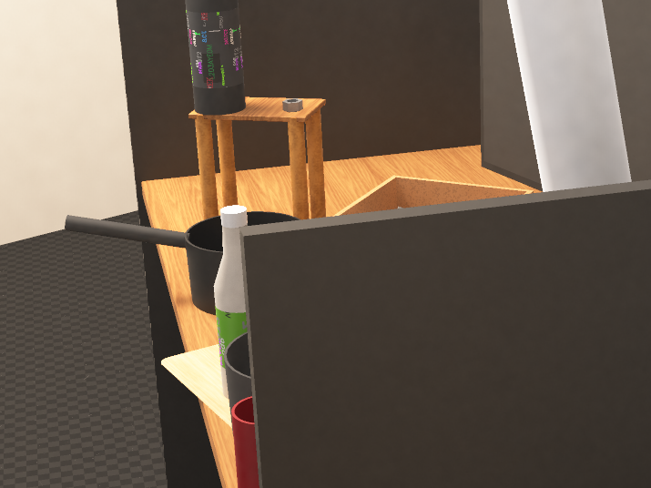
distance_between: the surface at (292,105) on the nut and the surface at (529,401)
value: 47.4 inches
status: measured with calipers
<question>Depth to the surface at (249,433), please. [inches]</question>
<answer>62.2</answer>
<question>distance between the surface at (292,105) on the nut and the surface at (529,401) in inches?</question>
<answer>47.4</answer>
